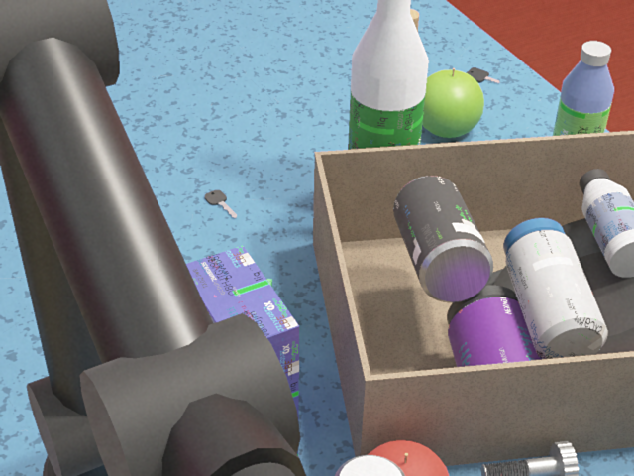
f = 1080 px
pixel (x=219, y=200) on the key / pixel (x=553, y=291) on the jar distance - 42.7cm
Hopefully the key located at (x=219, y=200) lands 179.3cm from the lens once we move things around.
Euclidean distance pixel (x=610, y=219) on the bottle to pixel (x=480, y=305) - 16.9cm
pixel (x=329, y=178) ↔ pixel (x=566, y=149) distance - 24.4cm
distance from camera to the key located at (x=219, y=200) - 118.5cm
